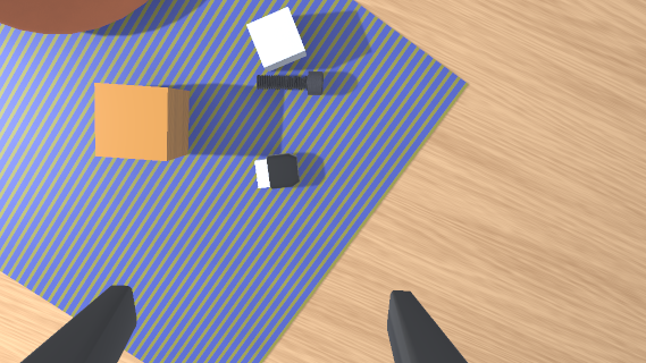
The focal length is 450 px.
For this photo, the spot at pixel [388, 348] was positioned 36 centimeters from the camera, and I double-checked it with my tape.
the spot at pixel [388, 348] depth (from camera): 36 centimeters
